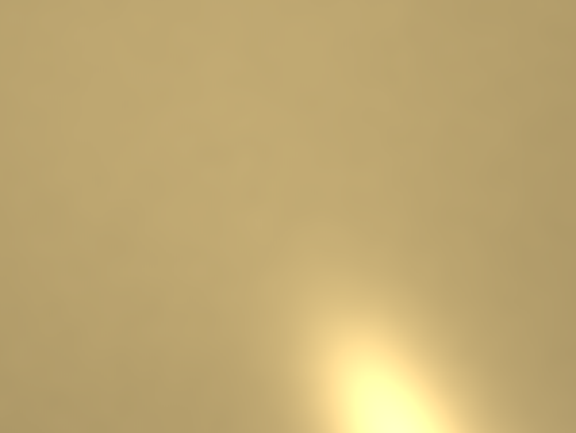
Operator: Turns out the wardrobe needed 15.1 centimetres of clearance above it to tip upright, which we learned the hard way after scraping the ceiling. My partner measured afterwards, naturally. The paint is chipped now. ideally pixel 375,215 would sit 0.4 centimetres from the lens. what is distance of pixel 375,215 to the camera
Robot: 0.5 centimetres
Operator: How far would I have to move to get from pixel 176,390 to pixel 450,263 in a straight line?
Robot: 0.5 centimetres
